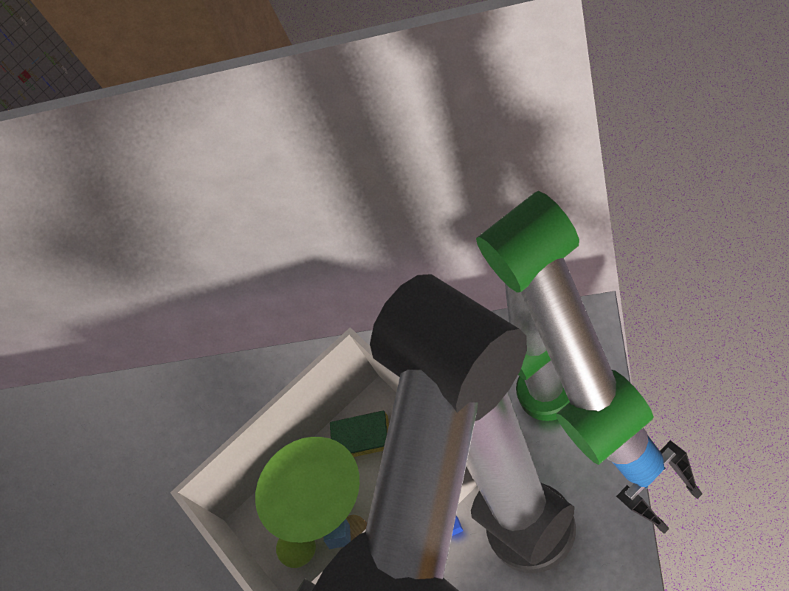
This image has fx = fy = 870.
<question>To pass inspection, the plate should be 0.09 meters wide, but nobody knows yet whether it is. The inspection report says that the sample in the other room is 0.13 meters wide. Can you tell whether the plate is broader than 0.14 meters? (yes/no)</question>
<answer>Yes</answer>
